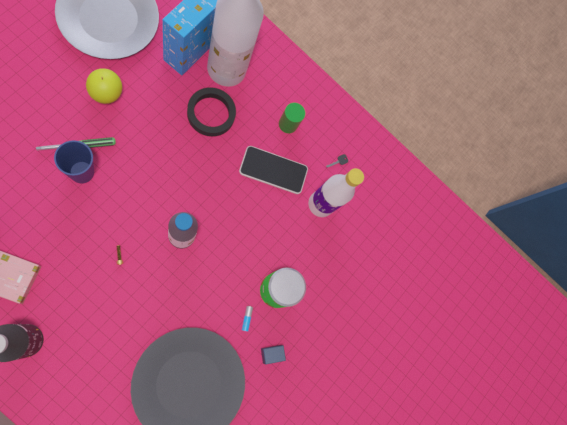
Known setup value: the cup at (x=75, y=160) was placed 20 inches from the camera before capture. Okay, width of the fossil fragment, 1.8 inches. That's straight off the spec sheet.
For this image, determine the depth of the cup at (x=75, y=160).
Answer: 20 inches
